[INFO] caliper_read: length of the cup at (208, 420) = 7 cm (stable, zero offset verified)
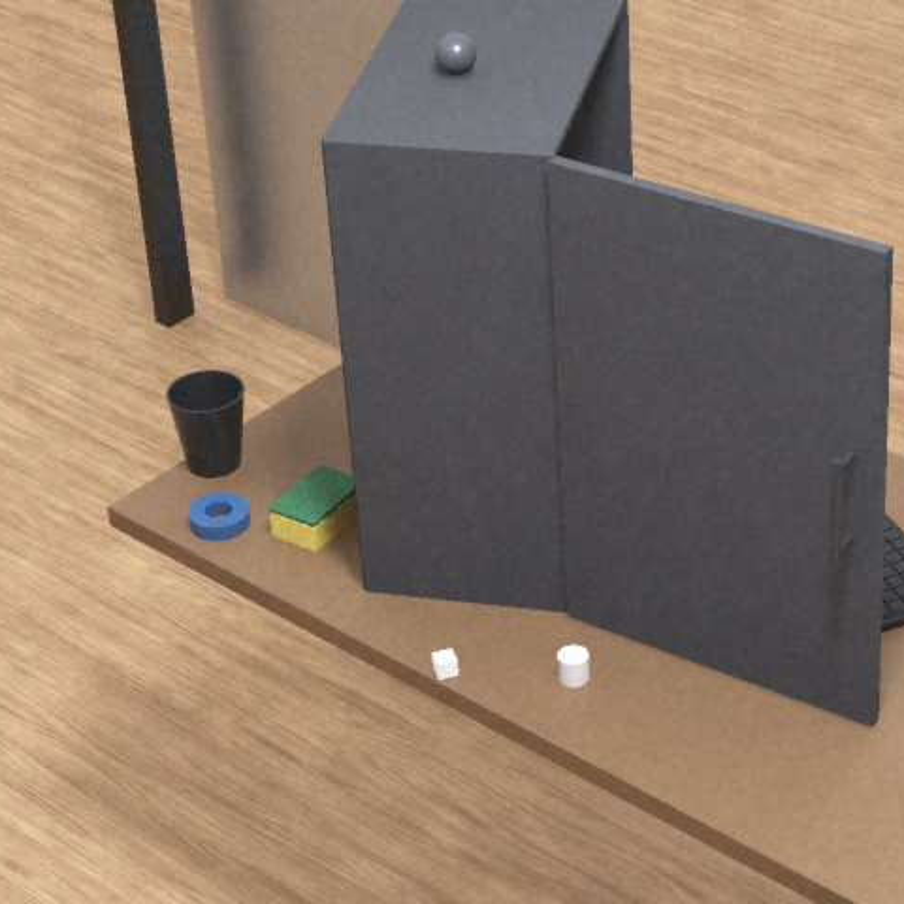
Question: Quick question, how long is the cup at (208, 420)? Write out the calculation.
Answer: Real span = 7.0 cm (your figure)
So the length is 7.0 cm.
